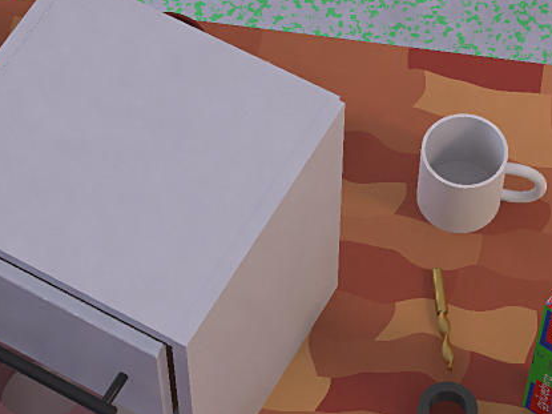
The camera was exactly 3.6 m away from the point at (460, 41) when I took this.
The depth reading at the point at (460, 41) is 3.6 m.
